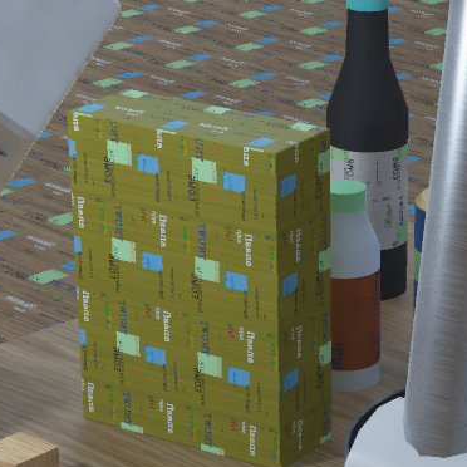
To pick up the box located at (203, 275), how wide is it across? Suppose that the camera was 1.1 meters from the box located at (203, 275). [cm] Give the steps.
Depth = 110.0 cm (as stated)
Edge pixels: (77, 281), (330, 279)
Apparent span = sqrt((330 - 77)^2 + (281 - 279)^2) = 253 px
Focal length: about 2300 px
Real span = depth * apparent span / focal length = 110.0 * 253 / 2300 = 12.1 cm
